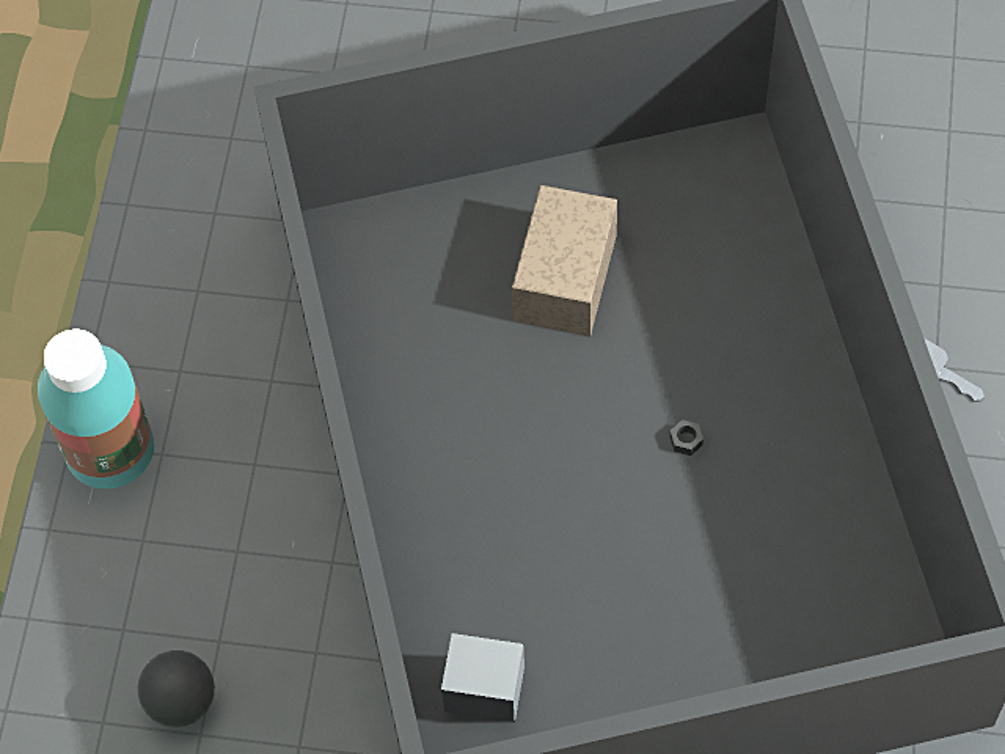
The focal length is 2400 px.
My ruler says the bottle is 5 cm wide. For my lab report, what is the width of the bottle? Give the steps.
True span ≈ 5.0 cm, as given
So the width is 5.0 cm.
